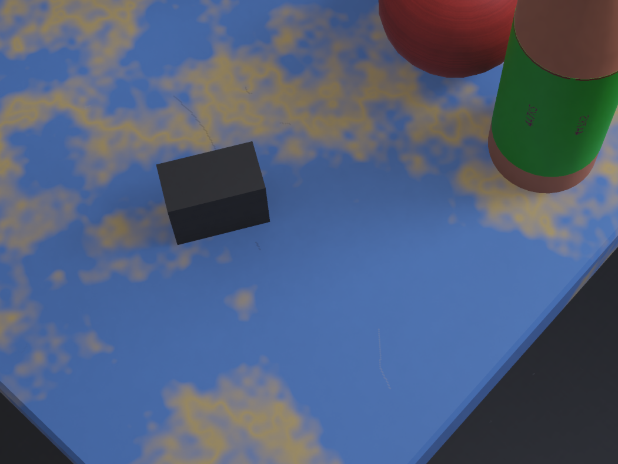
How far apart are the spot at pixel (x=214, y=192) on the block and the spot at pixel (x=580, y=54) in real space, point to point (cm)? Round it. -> 15
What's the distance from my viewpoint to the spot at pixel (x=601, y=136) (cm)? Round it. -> 48
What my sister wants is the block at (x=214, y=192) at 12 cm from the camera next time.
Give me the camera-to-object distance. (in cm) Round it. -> 48
